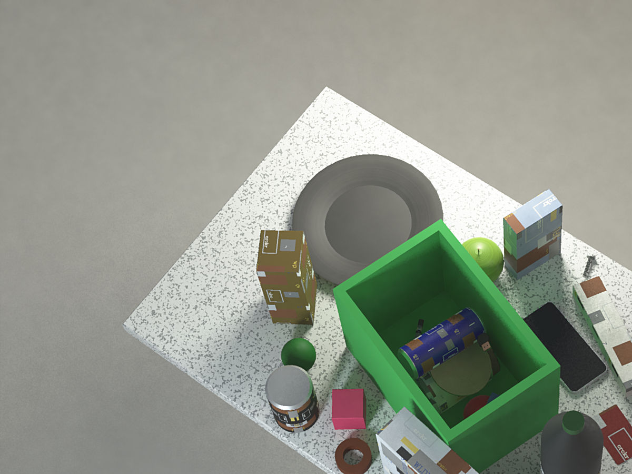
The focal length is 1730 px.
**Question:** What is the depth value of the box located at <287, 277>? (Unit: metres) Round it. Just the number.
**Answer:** 2.7

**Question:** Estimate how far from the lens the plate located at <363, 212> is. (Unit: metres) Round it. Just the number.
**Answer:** 2.9

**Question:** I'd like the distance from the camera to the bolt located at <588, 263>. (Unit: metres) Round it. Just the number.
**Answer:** 2.8

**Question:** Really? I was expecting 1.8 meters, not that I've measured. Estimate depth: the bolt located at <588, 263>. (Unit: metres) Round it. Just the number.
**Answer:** 2.8

